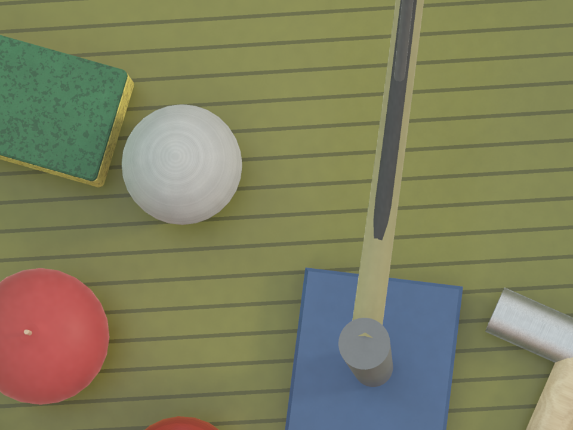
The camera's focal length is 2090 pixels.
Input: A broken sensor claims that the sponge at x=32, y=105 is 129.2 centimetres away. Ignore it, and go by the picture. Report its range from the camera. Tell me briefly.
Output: The camera sees the sponge at x=32, y=105 at a depth of 117.1 centimetres.
